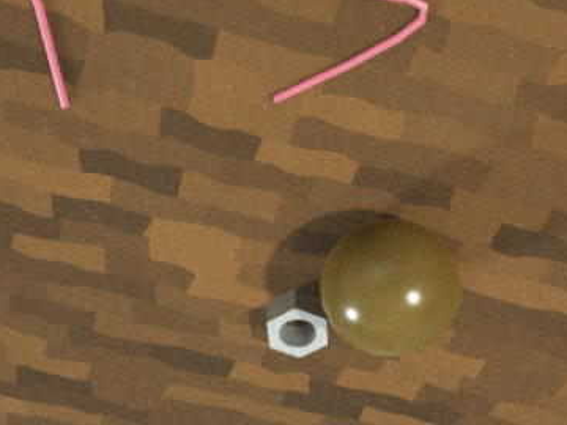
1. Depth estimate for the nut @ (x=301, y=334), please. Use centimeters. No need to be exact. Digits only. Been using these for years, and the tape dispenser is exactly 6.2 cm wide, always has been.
41
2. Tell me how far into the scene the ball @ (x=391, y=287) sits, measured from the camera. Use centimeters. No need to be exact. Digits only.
32
